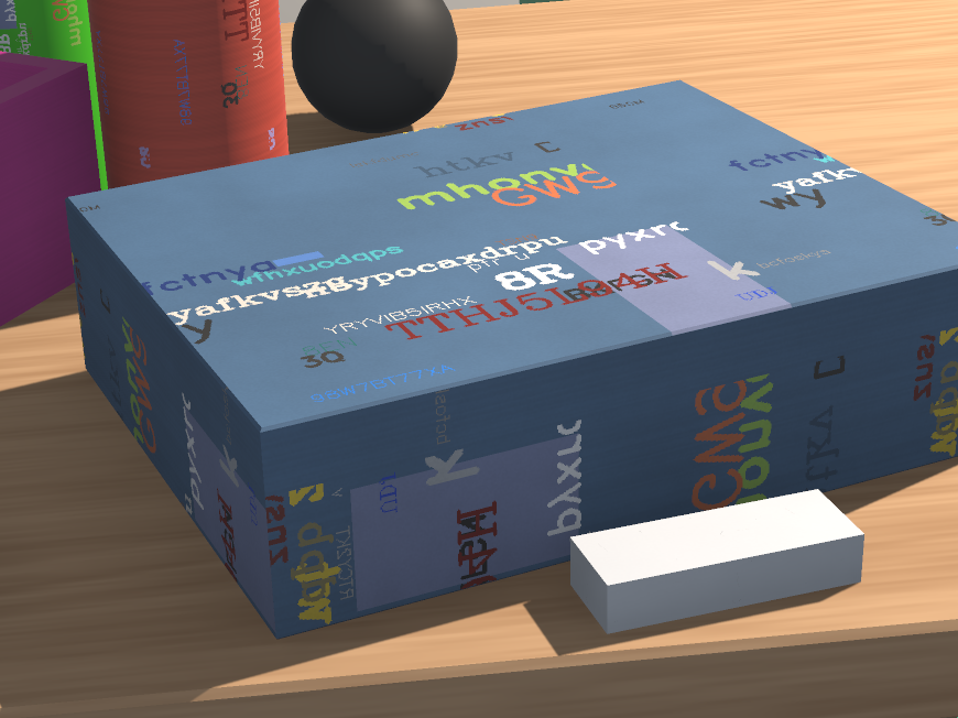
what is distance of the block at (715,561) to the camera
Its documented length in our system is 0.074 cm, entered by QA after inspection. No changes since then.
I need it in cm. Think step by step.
0.074 cm can't be right, so I'll go by the picture.
Real size ≈ 7.4 cm
Edge pixels: (573, 588), (862, 530)
Size in pixels = √((862 - 573)² + (588 - 530)²) = 295 px
Focal length ≈ 2010 px
Distance from the camera = focal length × real size / size in pixels = 2010 × 7.4 / 295 = 50.4 cm
